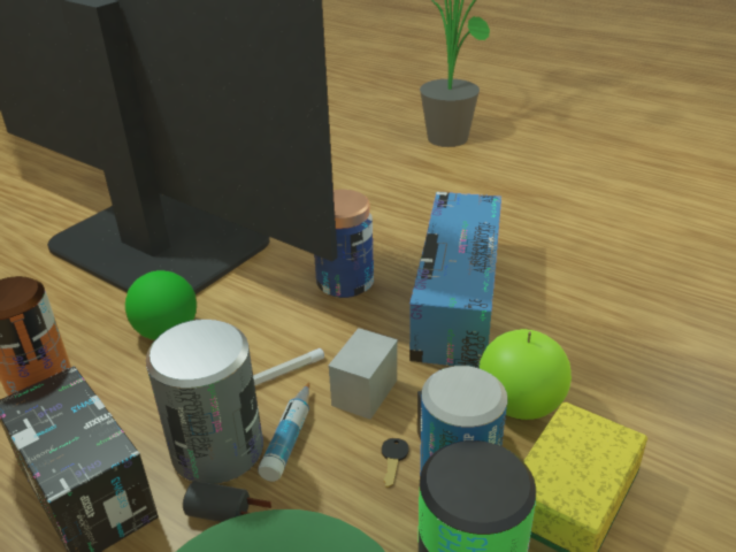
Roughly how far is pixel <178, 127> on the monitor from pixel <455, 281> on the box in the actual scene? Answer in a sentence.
They're about 30.9 centimeters apart.
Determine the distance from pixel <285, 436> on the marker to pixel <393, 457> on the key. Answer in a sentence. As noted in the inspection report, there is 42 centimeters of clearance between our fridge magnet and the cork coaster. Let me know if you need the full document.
It's about 8.7 centimeters.
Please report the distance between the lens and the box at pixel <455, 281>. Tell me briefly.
About 67.1 centimeters.
